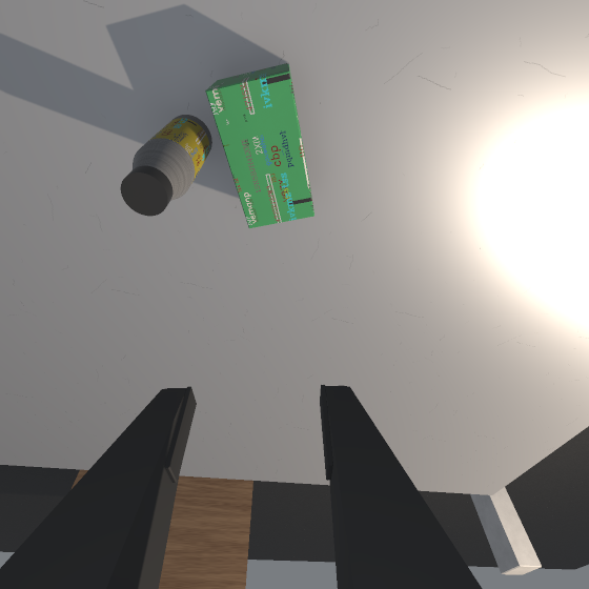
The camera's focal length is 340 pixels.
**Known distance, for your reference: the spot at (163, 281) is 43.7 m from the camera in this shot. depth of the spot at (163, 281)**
I think there's been a mix-up: it looks like 43.7 cm, not 43.7 m.

